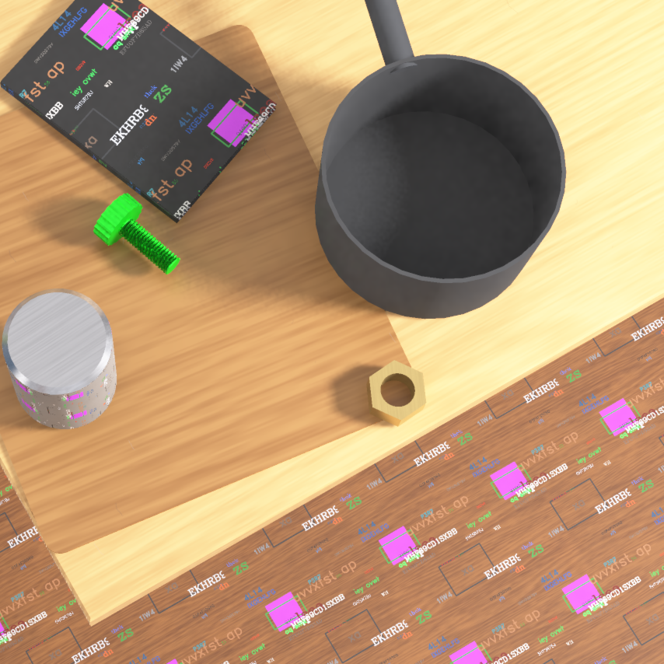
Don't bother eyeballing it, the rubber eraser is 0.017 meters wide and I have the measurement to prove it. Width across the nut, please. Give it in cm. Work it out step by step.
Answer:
Distance ≈ 132.9 cm
Edges: (367, 380), (424, 406)
Size in pixels = sqrt((424 - 367)^2 + (406 - 380)^2) = 63 px
Focal length ≈ 1870 px
True size = distance * size in pixels / focal length = 132.9 * 63 / 1870 = 4.5 cm
